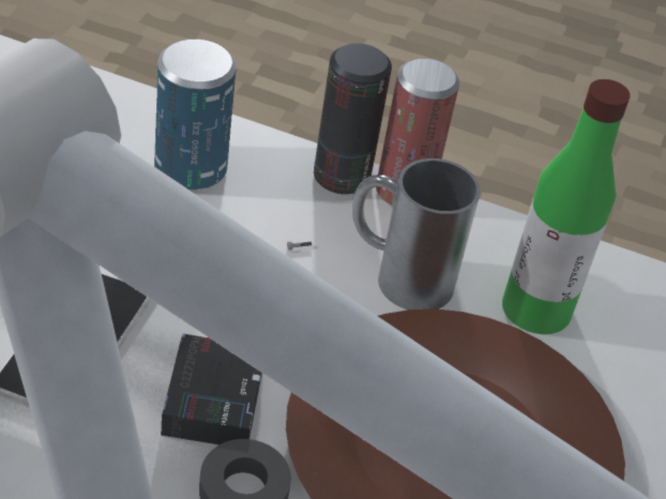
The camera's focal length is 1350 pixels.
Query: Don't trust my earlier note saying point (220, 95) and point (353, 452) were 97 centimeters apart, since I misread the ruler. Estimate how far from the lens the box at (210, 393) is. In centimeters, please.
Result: 100.2 cm
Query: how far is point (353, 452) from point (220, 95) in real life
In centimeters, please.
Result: 32.5 cm
